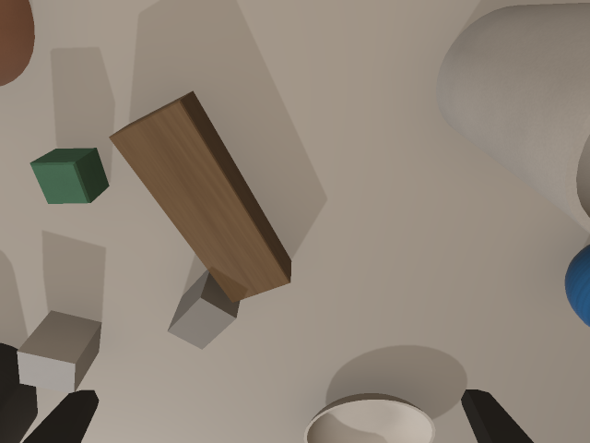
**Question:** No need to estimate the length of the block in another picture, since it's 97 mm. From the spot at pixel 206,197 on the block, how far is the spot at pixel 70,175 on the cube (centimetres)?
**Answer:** About 7.5 cm, straight-line.

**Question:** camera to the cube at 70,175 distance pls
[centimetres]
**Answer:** I'd say 19.2 cm.

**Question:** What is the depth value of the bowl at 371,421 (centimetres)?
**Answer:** Approximately 35.4 cm.

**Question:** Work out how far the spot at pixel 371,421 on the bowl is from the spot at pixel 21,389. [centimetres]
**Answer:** ~33 cm

